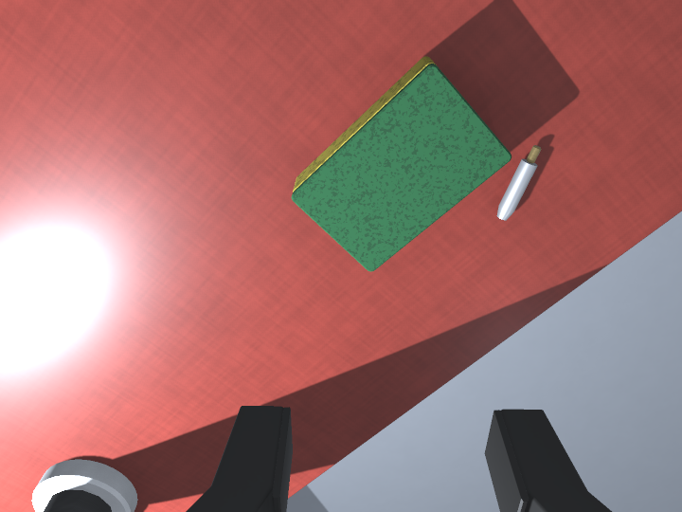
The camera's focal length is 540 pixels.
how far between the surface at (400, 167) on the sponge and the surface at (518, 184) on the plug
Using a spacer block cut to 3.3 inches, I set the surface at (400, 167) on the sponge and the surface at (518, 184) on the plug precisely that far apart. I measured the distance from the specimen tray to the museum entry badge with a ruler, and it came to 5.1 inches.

3.3 inches

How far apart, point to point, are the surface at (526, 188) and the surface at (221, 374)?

10.7 inches

